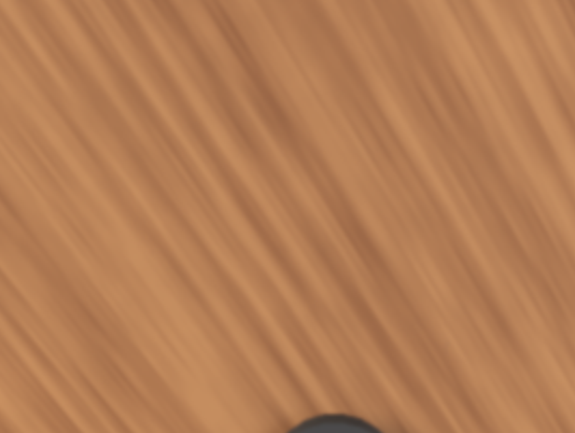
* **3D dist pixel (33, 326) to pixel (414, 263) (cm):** 6.8
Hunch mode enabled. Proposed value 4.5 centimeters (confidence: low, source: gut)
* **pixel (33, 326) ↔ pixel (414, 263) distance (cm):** 6.8
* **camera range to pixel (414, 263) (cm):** 15.2
